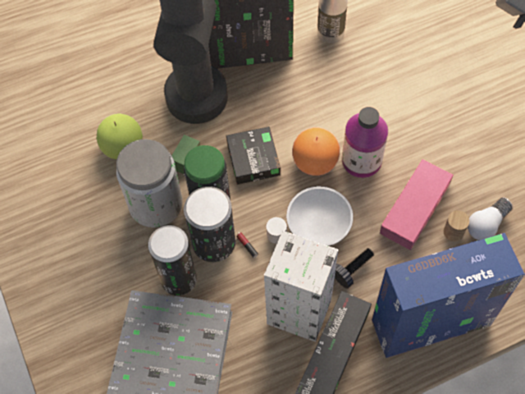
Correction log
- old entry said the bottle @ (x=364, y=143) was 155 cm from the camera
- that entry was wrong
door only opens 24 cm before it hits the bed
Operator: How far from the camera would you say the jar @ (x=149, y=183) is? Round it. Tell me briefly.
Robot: It's about 117 cm away.
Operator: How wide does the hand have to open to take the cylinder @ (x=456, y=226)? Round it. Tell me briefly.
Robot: roughly 3 cm
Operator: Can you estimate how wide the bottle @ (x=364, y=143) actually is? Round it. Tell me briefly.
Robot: I'd put it at 6 cm.
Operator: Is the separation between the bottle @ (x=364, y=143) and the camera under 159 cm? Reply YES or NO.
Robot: YES
